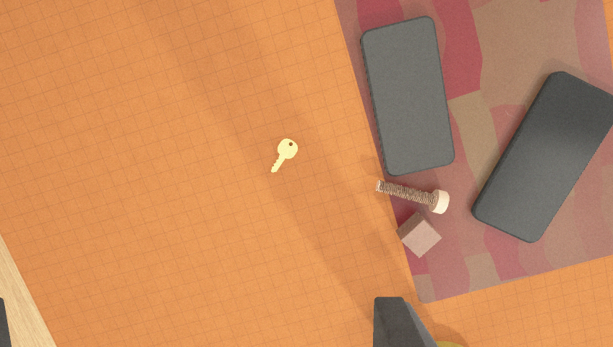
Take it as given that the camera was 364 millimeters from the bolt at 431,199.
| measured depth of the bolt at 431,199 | 364 millimeters |
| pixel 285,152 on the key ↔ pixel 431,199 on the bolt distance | 150 millimeters |
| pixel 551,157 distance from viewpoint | 359 millimeters |
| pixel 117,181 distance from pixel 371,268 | 280 millimeters |
